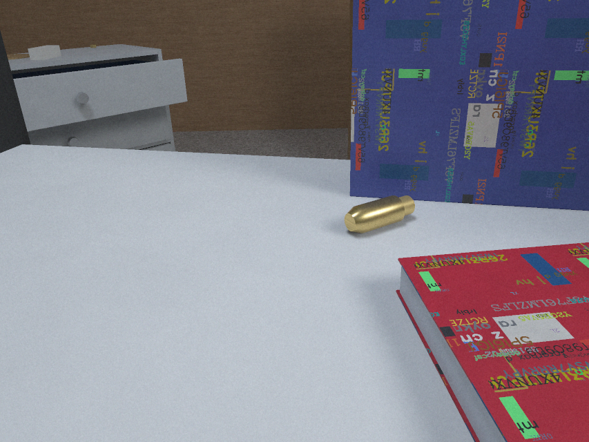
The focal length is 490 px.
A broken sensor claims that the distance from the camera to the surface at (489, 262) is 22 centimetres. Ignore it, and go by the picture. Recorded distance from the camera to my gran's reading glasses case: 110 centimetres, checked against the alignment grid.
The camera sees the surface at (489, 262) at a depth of 25 centimetres.
